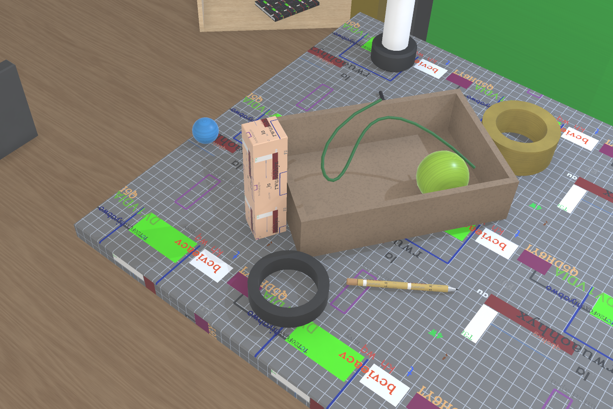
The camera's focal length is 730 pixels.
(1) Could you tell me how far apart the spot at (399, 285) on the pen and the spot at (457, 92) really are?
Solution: 332 millimeters
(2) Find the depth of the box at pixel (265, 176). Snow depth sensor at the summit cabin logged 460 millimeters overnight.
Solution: 907 millimeters
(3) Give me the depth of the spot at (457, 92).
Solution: 1097 millimeters
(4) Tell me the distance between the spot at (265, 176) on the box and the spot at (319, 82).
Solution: 364 millimeters
